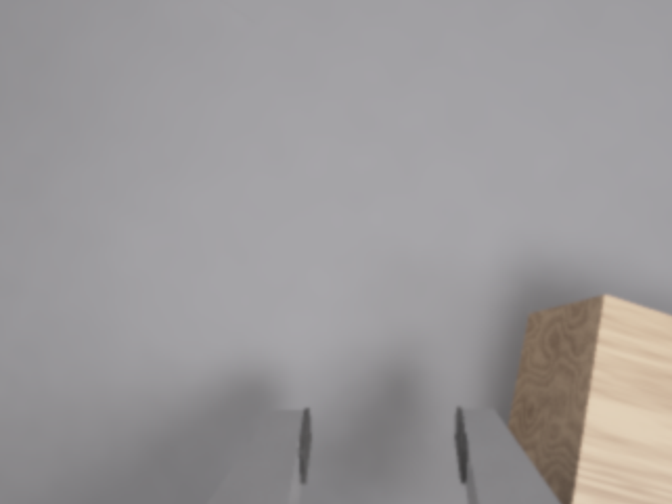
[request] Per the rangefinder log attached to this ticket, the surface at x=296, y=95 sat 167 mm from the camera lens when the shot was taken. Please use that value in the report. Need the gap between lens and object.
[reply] 167 mm.
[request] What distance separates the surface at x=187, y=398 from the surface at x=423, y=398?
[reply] ~51 mm.
